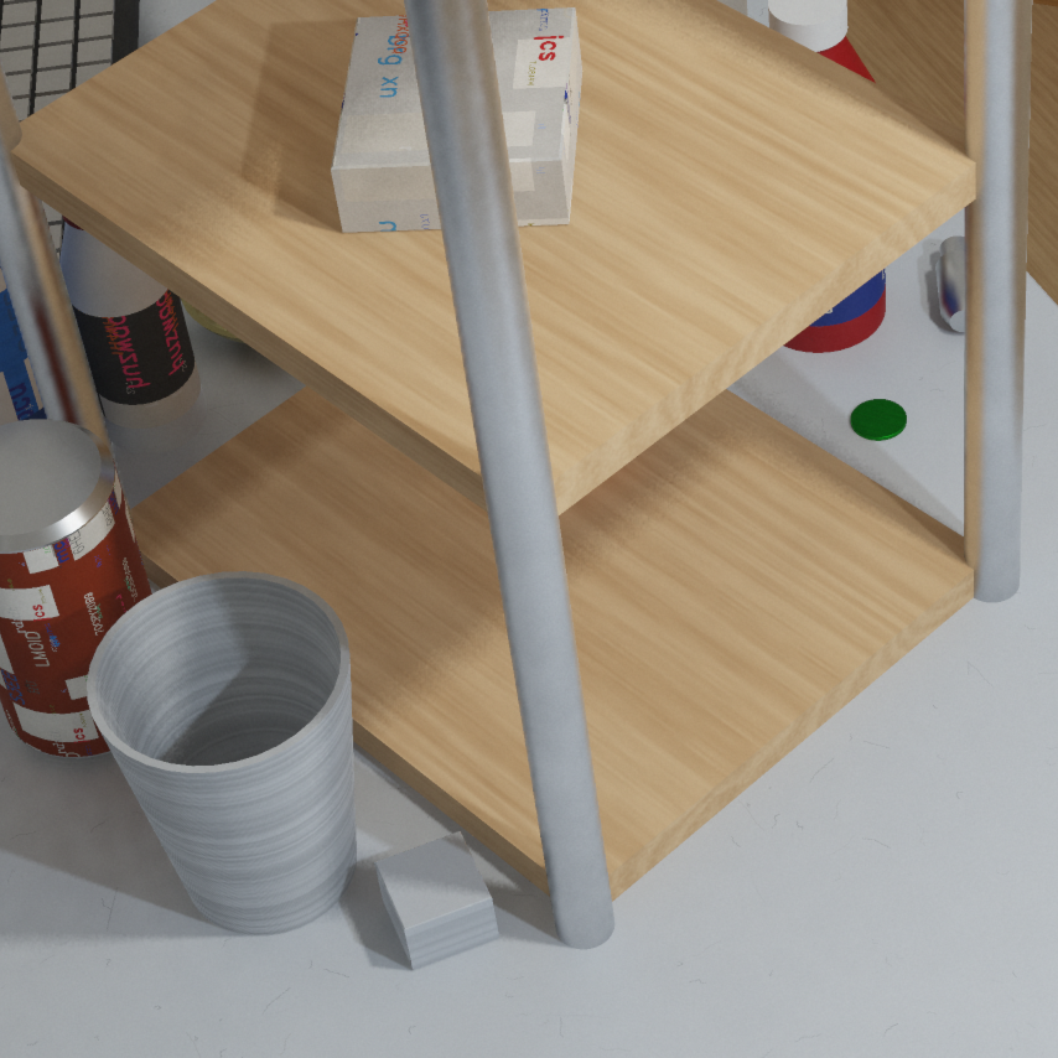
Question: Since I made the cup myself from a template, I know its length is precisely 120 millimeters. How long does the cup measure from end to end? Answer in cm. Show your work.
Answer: True size: about 12.0 cm, as given
Answer: 12.0 cm
